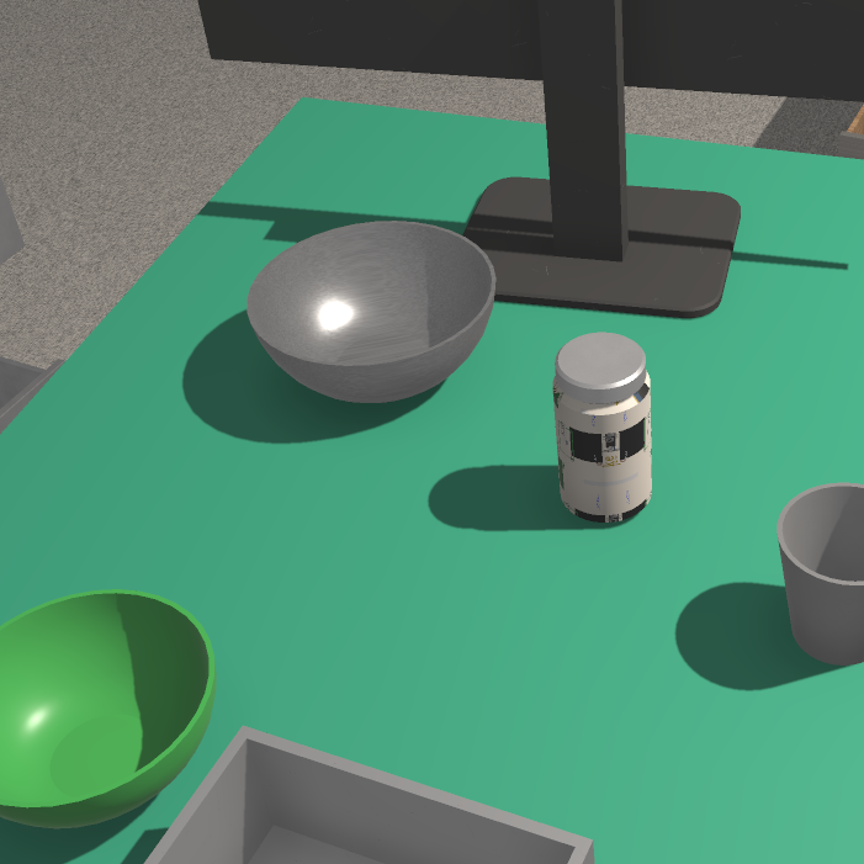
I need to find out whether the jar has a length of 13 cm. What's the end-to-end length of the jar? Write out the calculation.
Distance ~ 91.1 cm
Edge pixels: (600, 333), (604, 521)
Span in pixels = sqrt((604 - 600)**2 + (521 - 333)**2) = 188 px
Focal length ~ 1460 px
True span = distance * span in pixels / focal length = 91.1 * 188 / 1460 = 11.7 cm
